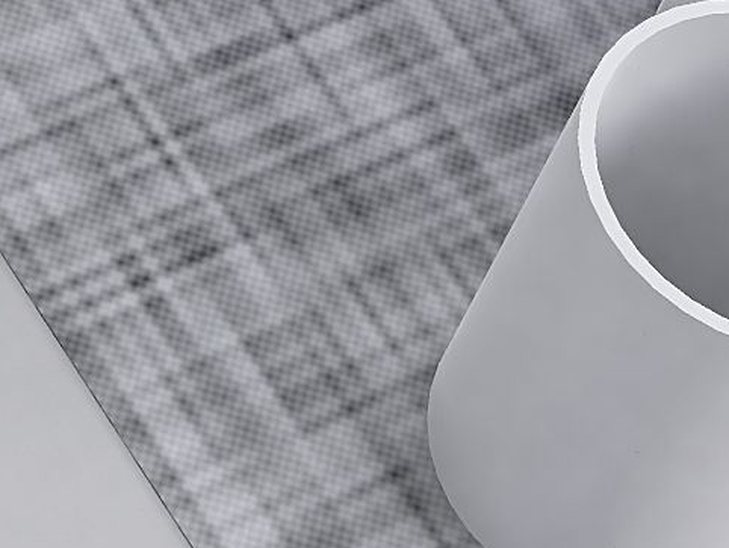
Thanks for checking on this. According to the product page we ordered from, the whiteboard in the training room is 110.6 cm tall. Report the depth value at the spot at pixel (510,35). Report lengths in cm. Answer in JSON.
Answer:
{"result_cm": 74.3}
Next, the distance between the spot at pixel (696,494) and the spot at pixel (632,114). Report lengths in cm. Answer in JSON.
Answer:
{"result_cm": 7.3}
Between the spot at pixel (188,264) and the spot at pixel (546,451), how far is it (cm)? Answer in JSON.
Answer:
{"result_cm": 9.3}
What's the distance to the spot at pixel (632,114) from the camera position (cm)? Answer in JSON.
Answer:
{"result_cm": 64.9}
